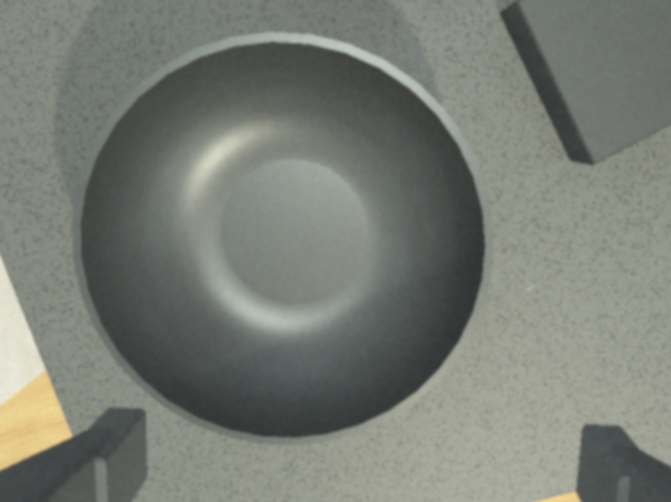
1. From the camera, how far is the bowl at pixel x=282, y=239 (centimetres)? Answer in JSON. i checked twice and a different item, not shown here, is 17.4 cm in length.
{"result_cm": 25.9}
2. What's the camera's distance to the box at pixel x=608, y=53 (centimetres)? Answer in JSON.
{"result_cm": 21.7}
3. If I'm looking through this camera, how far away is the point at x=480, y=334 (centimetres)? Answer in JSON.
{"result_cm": 26.9}
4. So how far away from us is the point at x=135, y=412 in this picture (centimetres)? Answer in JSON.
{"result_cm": 12.6}
